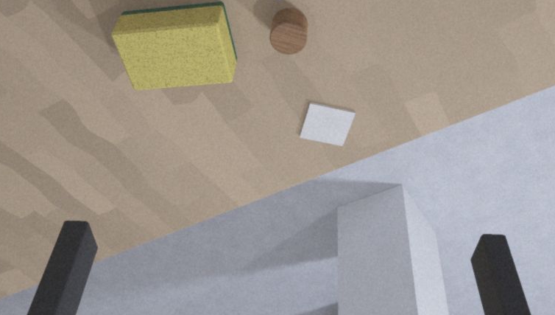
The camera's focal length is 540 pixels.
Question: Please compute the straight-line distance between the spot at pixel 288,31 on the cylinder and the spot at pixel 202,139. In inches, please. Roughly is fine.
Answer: 7 inches.

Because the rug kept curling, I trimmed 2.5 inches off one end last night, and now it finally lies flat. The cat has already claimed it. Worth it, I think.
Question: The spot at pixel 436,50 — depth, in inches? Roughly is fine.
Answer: 19 inches.

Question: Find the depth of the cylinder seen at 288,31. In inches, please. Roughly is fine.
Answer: 18 inches.

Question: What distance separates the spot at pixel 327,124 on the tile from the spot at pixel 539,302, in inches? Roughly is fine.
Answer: 85 inches.

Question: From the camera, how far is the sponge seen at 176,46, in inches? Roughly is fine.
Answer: 18 inches.

